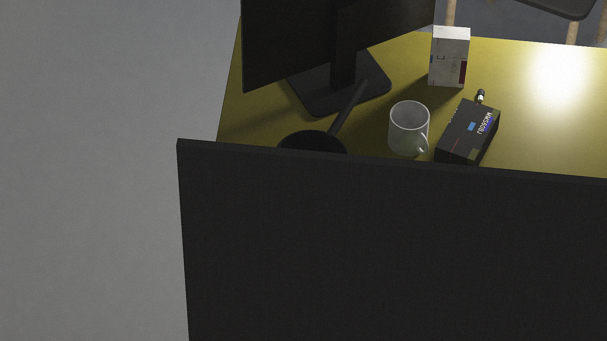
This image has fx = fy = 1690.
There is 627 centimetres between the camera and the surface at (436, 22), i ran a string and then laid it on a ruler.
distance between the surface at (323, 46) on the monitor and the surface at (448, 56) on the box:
34 centimetres
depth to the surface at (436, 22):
627 centimetres
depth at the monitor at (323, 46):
449 centimetres
